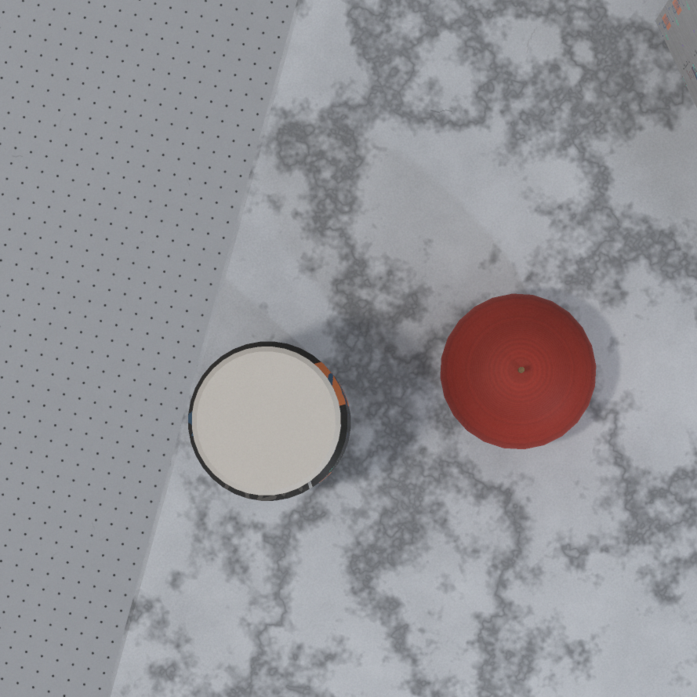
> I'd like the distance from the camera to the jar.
4.5ft
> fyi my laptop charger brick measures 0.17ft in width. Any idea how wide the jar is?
0.2ft
